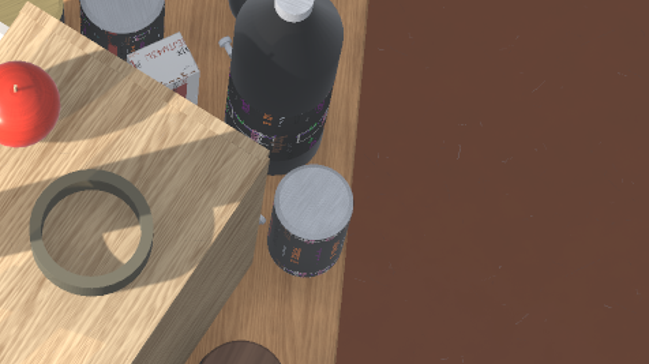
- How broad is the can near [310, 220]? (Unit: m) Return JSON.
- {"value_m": 0.06}
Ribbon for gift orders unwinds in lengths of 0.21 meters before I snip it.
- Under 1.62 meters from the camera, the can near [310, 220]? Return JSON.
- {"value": false}
